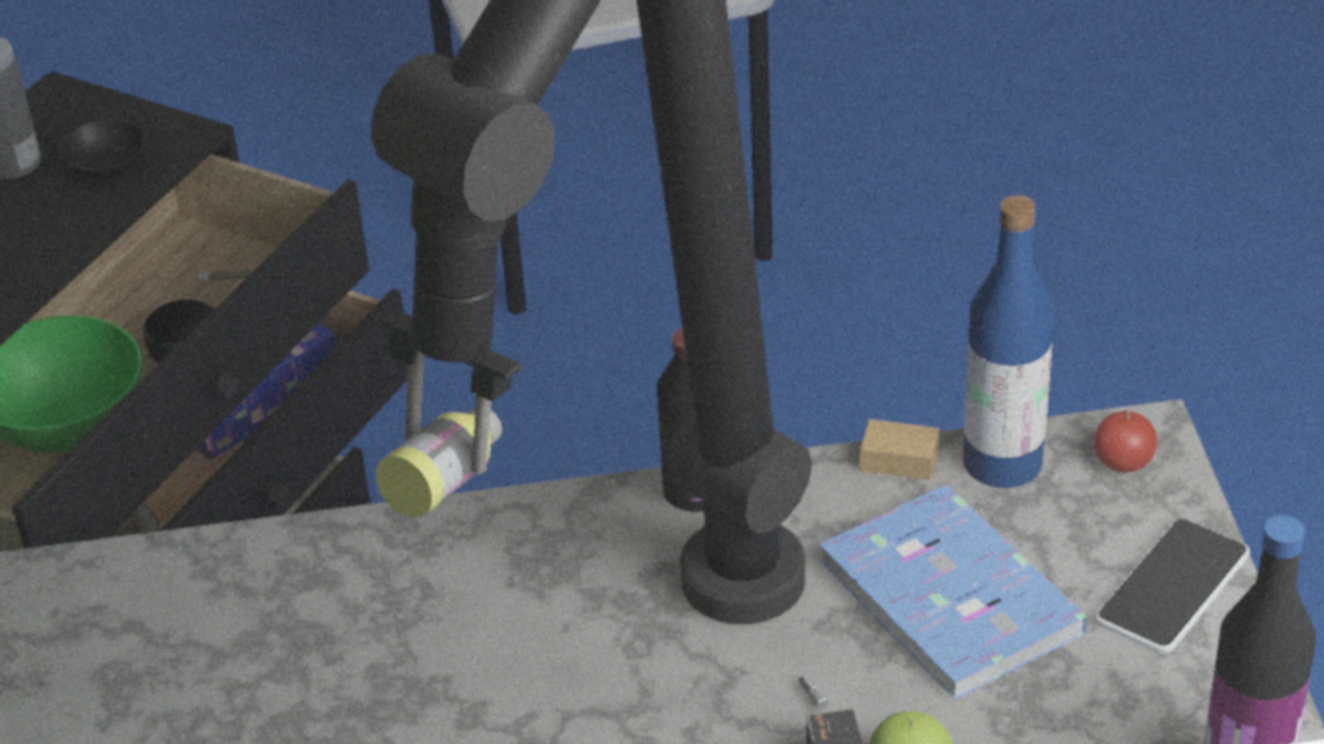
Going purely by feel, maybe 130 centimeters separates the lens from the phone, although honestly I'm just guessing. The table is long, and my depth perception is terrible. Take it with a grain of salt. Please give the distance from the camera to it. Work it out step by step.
True size ~ 7.6 cm
Endpoints: (1142, 560), (1204, 610)
Size in pixels = sqrt((1204 - 1142)**2 + (610 - 560)**2) = 80 px
Focal length ~ 2690 px
Depth = focal length * true size / size in pixels = 2690 * 7.6 / 80 = 255.6 cm
